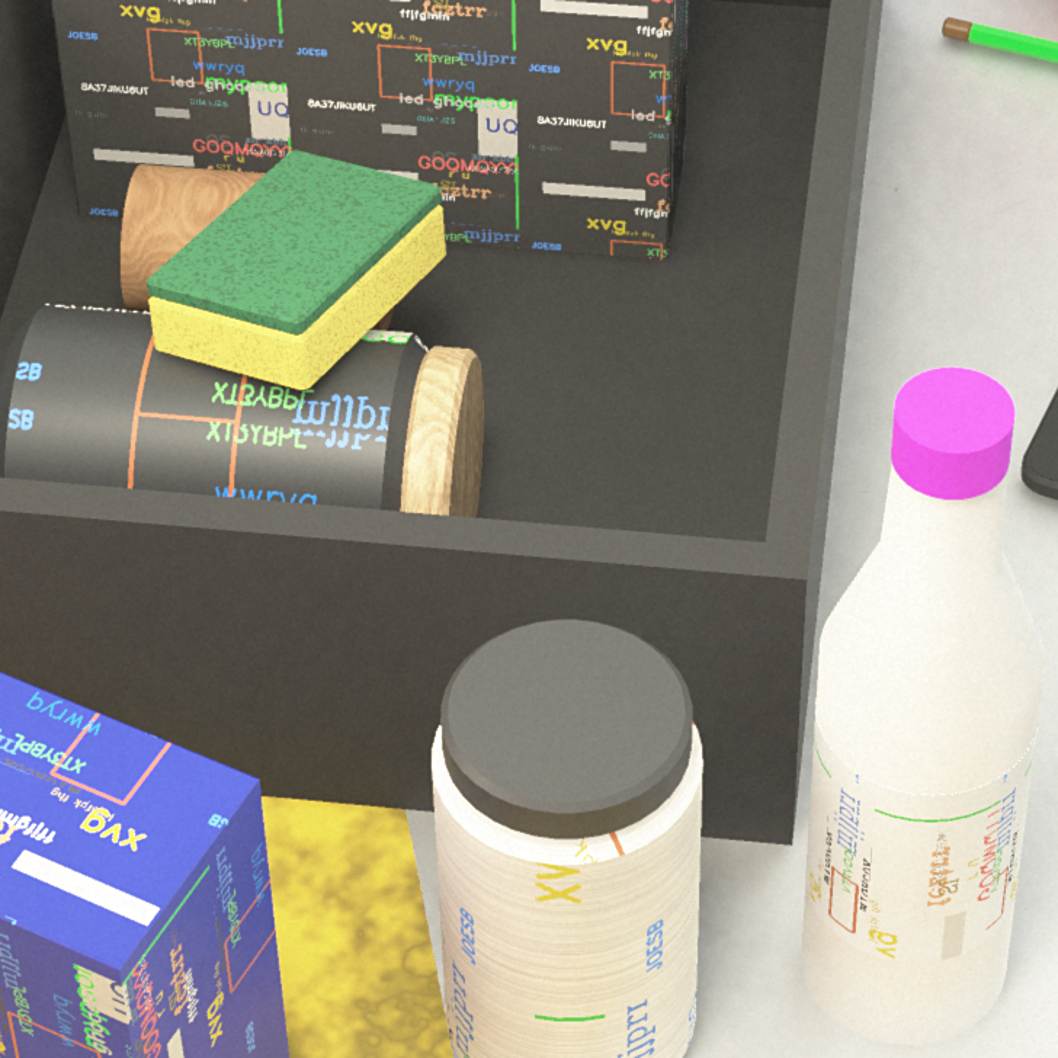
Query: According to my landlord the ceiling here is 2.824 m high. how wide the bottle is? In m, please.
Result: 0.058
